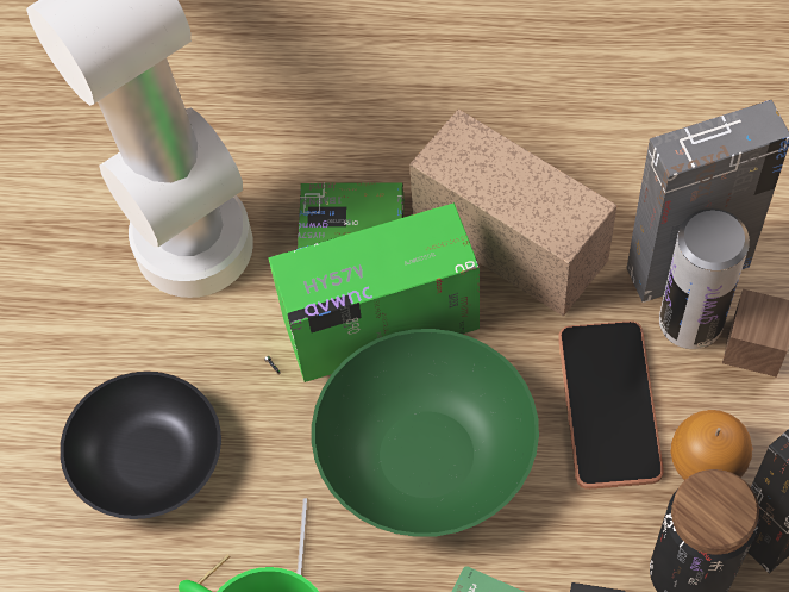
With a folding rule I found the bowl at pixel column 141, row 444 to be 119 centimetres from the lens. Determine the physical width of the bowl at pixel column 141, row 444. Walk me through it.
Distance = 119.0 cm (given)
Edge pixels: (60, 445), (220, 445)
Span in the image = 220 − 60 = 160 px
Focal length ≈ 1520 px
True span = distance × span in the image ÷ focal length = 119.0 × 160 ÷ 1520 = 12.5 cm
